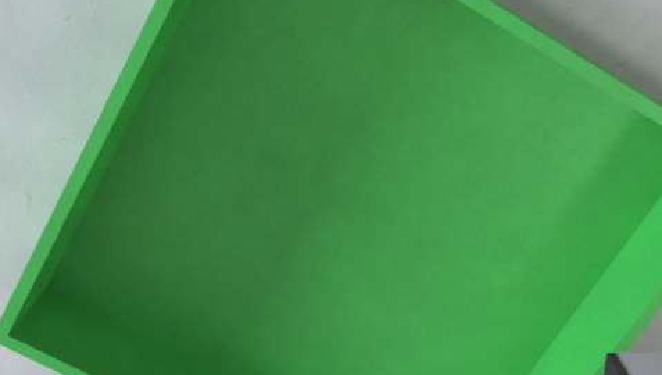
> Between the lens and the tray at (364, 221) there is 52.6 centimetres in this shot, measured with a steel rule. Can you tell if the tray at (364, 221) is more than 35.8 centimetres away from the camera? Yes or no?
yes
